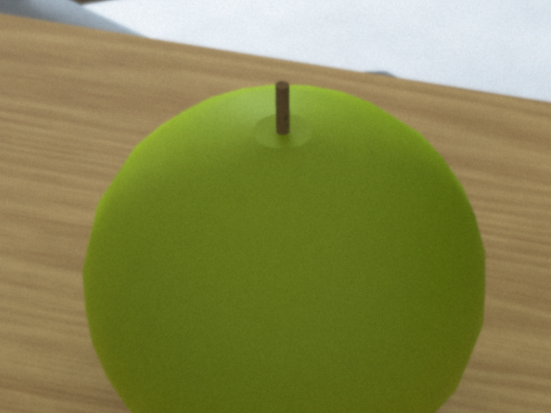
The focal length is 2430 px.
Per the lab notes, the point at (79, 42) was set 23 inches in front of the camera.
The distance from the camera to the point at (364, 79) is 22 inches.
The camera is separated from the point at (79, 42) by 23 inches.
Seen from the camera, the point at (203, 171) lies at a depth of 17 inches.
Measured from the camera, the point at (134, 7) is 57 inches away.
